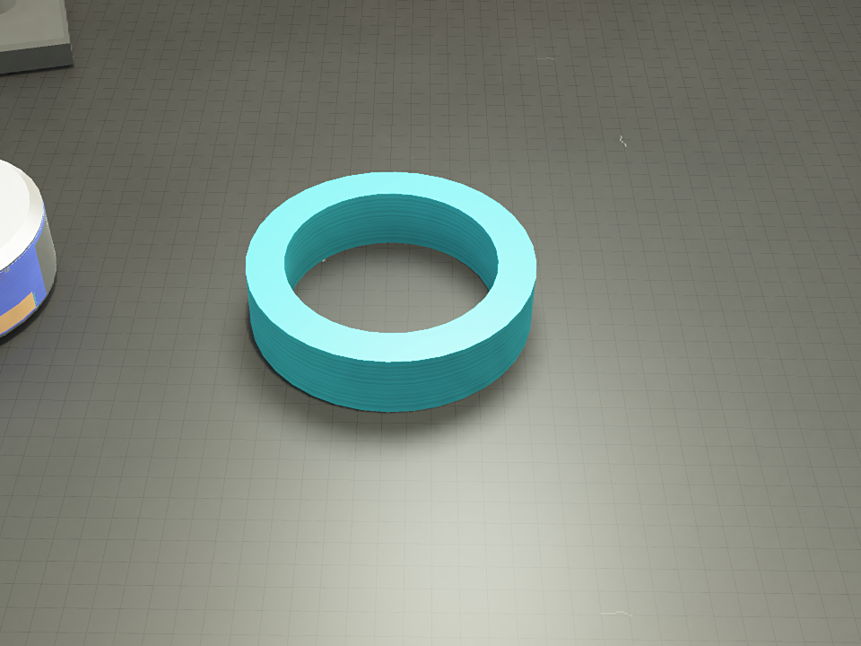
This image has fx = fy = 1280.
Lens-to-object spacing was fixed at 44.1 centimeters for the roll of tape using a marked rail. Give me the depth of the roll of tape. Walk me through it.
Depth ≈ 44.1 cm (your figure)
Answer: 44.1 cm
